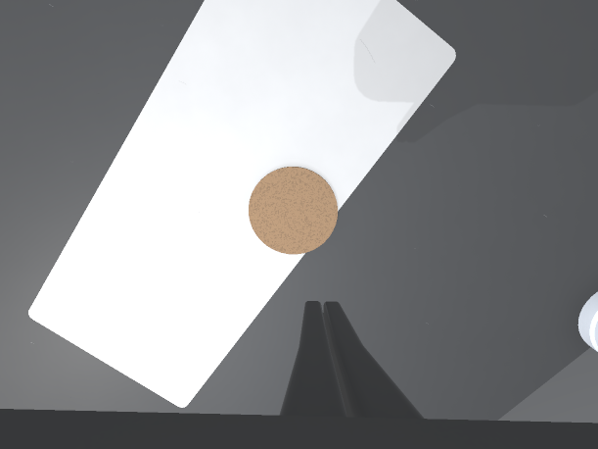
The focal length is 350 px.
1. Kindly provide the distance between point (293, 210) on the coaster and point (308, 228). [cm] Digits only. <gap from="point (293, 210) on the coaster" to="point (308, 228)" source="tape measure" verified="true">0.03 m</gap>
3
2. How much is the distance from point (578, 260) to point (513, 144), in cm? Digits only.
17.1
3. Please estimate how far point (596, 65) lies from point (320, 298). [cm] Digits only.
40.3
